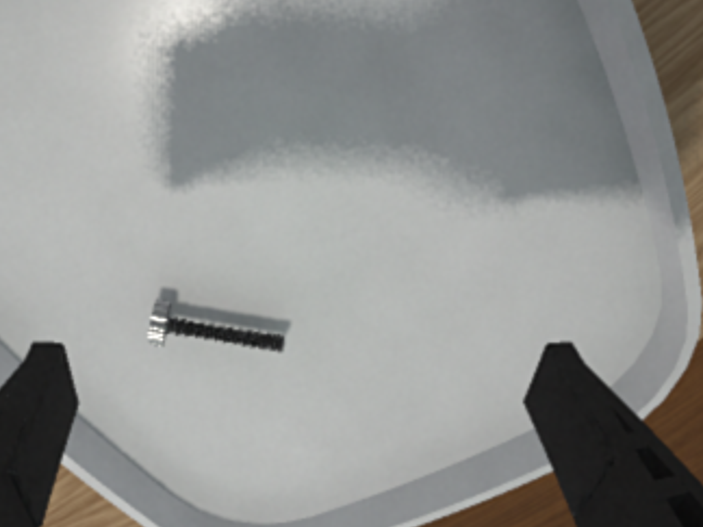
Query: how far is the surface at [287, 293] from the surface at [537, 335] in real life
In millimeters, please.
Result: 86mm.
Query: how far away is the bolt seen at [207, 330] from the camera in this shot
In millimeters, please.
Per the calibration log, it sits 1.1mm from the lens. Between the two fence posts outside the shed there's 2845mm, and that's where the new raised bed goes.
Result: That 1.1mm doesn't fit this picture. I'd estimate 164mm.
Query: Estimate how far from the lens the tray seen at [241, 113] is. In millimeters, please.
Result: 139mm.
